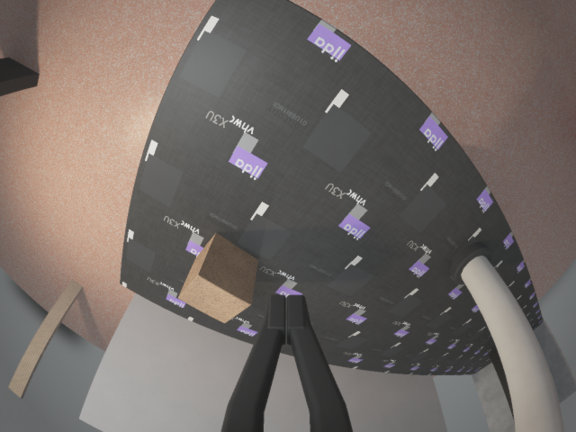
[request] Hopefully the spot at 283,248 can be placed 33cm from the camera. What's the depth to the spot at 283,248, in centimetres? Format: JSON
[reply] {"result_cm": 31.8}
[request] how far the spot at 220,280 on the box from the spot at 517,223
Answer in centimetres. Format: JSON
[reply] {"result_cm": 213.2}
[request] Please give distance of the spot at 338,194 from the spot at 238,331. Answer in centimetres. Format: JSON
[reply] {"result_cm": 35.6}
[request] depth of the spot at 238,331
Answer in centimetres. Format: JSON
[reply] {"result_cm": 44.1}
